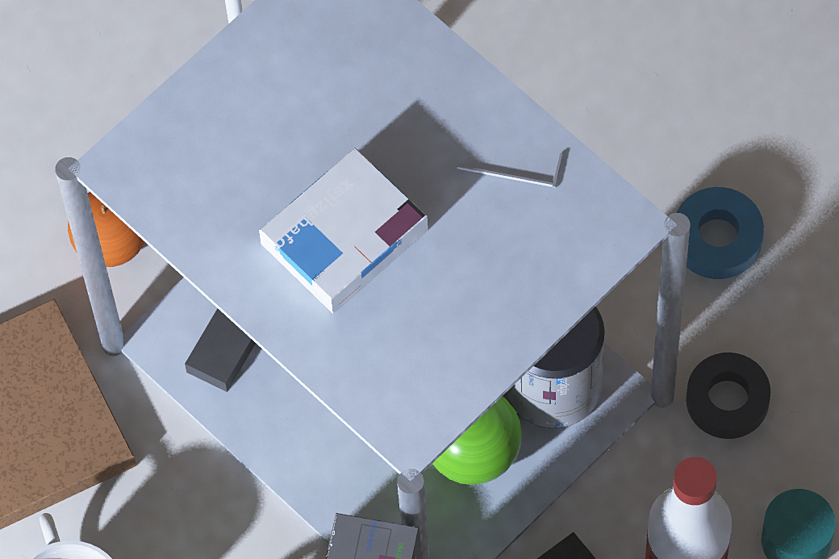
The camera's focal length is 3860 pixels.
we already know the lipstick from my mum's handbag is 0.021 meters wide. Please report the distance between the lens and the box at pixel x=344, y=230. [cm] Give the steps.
Real span ≈ 9.3 cm
Opposite edges: (292, 274), (394, 185)
Apparent span = sqrt((394 - 292)^2 + (274 - 185)^2) = 135 px
Distance = focal length * real span / apparent span = 3860 * 9.3 / 135 = 265.9 cm
